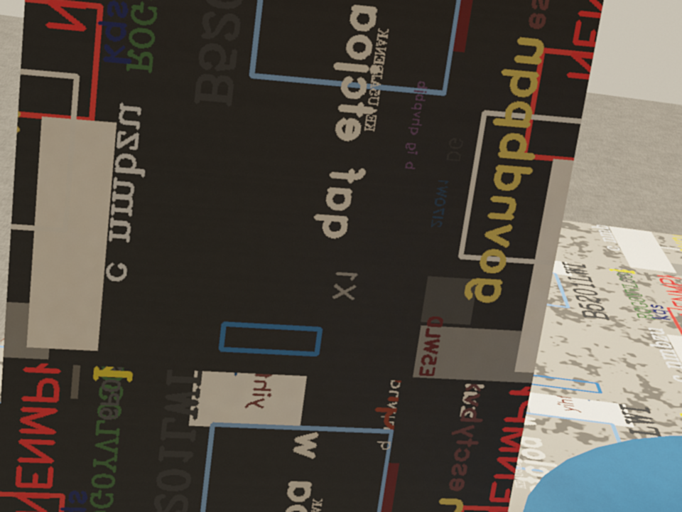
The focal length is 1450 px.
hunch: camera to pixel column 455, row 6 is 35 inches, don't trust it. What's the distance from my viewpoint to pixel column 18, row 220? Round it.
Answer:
~18 inches
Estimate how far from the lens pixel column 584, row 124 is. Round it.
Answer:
~181 inches
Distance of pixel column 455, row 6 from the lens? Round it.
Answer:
~18 inches
